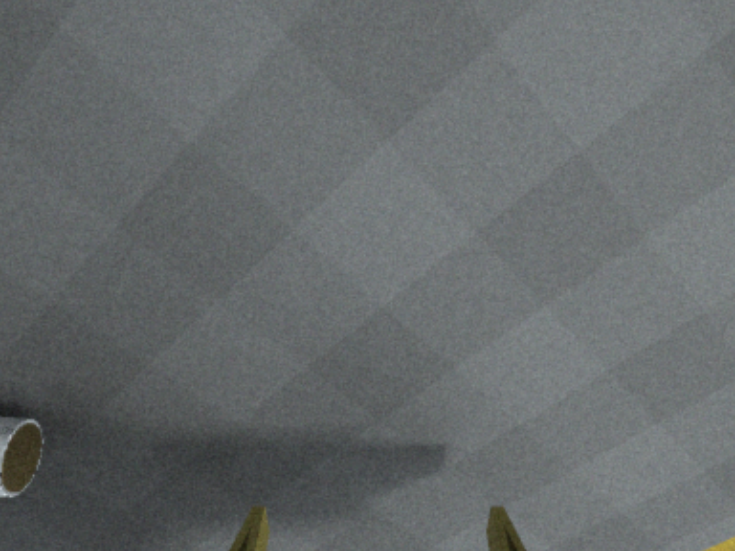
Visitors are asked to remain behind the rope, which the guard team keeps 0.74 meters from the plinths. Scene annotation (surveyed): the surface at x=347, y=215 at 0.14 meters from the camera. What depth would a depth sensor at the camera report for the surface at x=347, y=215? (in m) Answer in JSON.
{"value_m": 0.14}

